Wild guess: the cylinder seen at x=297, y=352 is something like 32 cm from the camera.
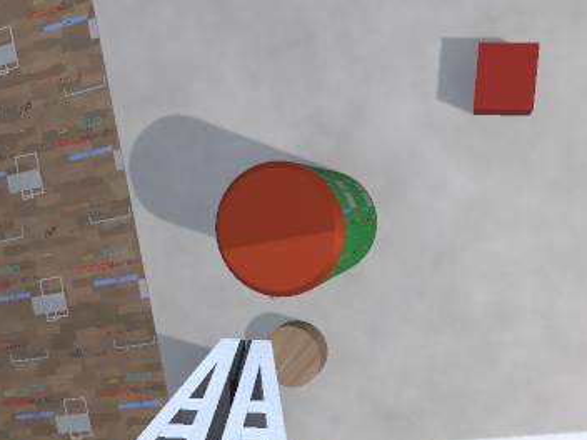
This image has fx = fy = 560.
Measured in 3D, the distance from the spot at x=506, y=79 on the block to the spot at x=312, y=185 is 14.6 cm.
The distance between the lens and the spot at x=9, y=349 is 164.4 cm.
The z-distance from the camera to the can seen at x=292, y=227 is 29.7 cm.
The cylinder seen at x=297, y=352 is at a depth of 39.4 cm.
